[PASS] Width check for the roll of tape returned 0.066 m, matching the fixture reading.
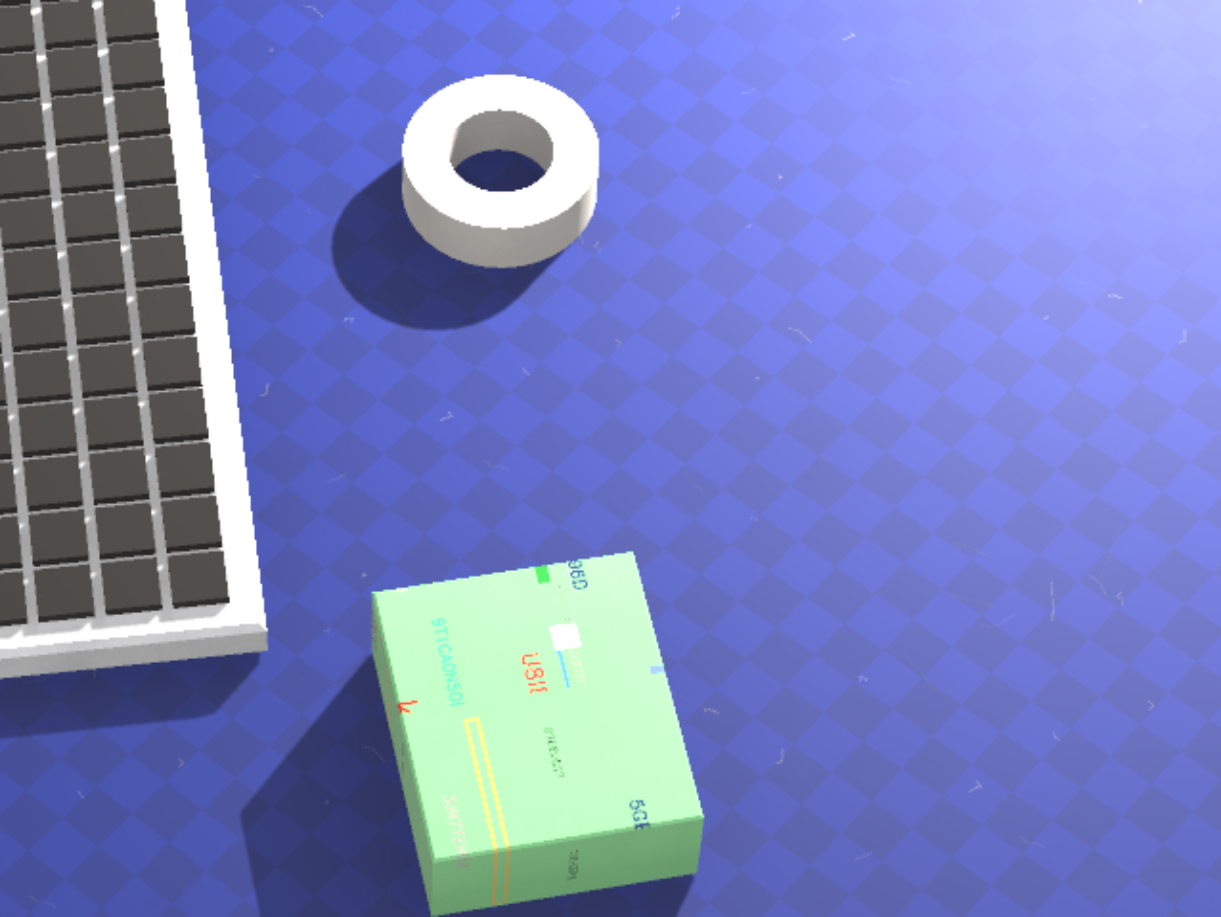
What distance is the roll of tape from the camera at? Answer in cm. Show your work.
Physical size = 6.6 cm (your figure)
Endpoints: (402, 171), (596, 171)
Size in the image = 596 - 402 = 194 px
Focal length ≈ 4250 px
Distance = focal length × physical size / size in the image = 4250 × 6.6 / 194 = 144.6 cm
